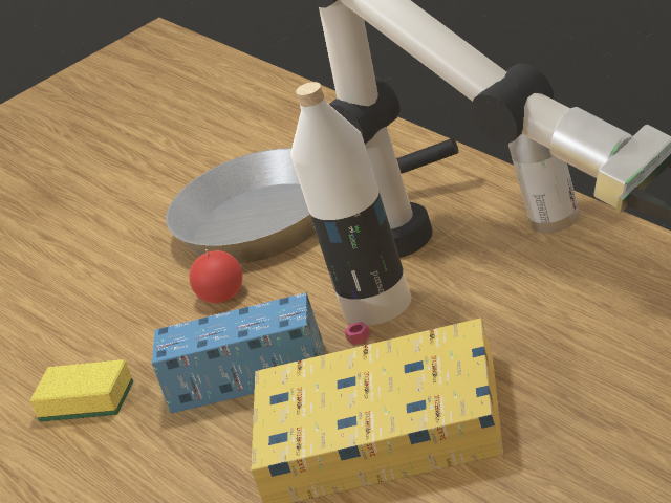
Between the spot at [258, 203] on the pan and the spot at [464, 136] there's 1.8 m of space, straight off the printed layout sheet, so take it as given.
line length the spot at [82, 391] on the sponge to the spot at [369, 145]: 0.56 m
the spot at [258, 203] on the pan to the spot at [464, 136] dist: 1.8 m
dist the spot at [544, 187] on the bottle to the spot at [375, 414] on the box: 0.54 m
